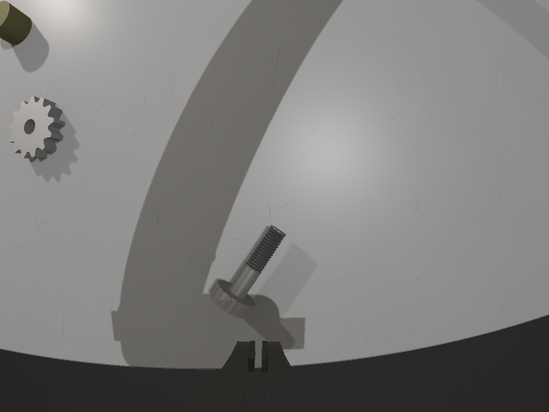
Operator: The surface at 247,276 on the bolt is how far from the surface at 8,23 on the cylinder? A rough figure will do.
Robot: In the real scene, the surface at 8,23 on the cylinder and the surface at 247,276 on the bolt are separated by 27 cm, point to point.
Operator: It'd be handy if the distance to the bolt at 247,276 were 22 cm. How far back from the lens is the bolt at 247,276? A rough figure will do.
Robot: Relative to the camera, the bolt at 247,276 sits at a depth of 21 cm.
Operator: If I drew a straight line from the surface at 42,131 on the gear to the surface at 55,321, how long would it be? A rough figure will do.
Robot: The distance from the surface at 42,131 on the gear to the surface at 55,321 is 15 cm.
